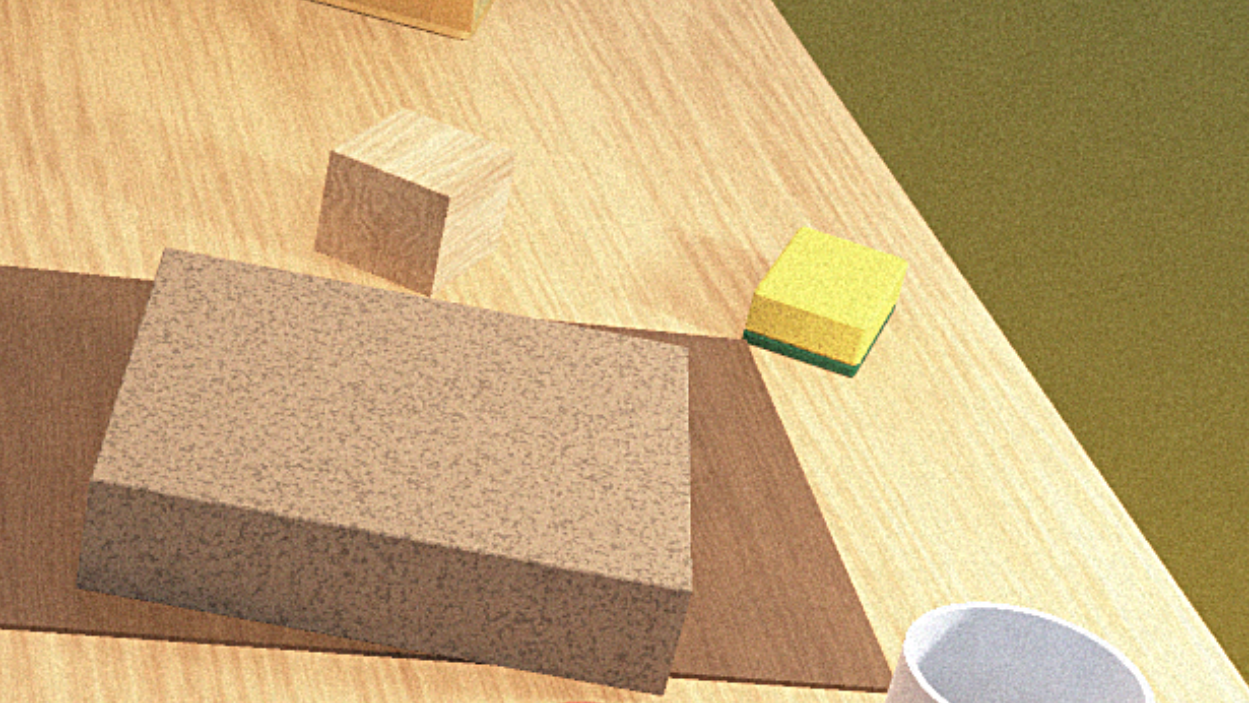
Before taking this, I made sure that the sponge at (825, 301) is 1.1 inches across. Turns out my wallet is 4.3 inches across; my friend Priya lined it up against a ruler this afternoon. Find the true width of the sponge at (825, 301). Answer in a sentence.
The sponge at (825, 301) measures 1.1 inches across.

